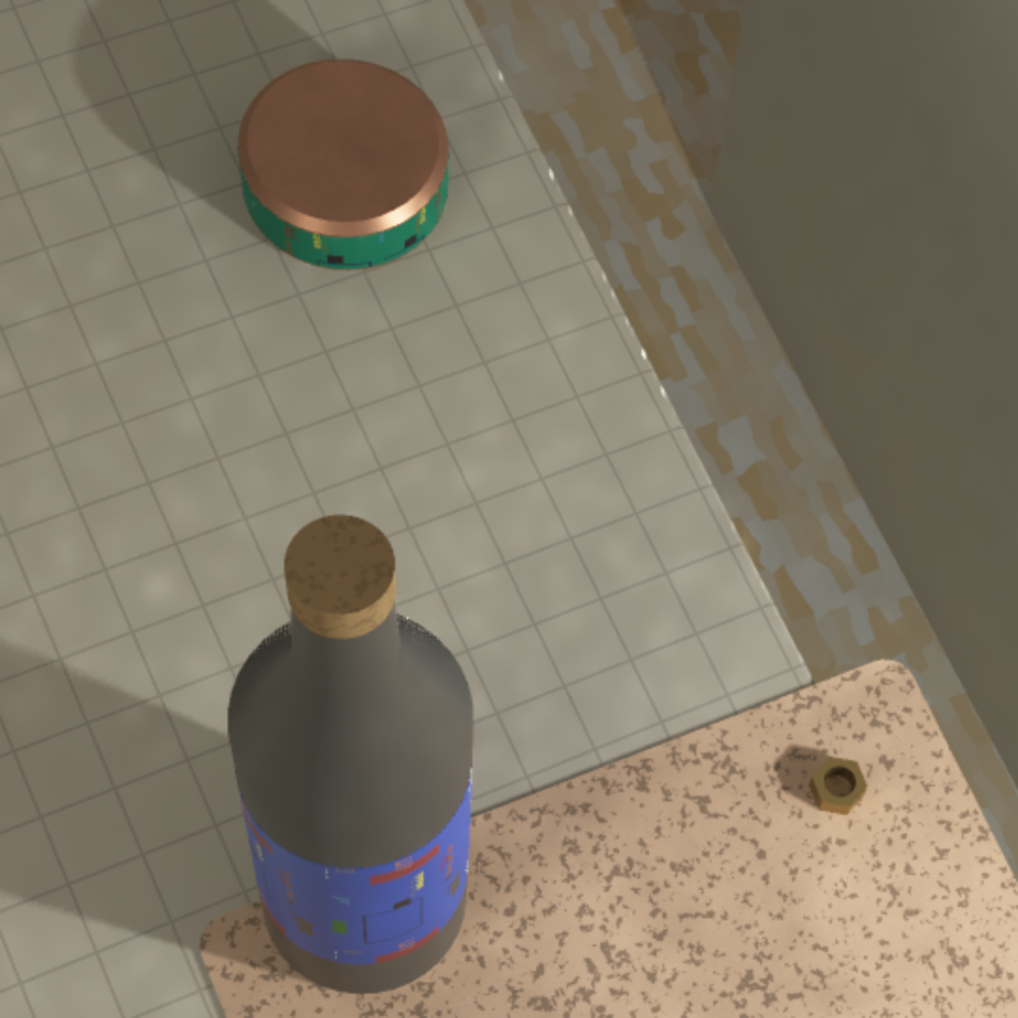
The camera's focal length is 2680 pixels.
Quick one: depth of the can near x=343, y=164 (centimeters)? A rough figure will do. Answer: 109
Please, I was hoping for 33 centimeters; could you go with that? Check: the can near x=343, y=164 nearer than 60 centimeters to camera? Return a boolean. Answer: false
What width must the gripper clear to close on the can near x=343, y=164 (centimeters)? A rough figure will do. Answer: 8
